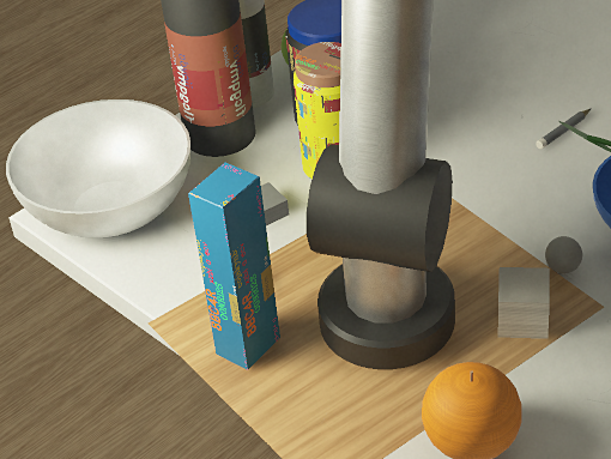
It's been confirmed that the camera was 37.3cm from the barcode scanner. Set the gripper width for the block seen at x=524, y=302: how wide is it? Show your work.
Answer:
Depth ~ 119.2 cm
Edges: (498, 303), (549, 303)
Apparent size = 549 - 498 = 51 px
Focal length ~ 1380 px
True size = depth * apparent size / focal length = 119.2 * 51 / 1380 = 4.4 cm
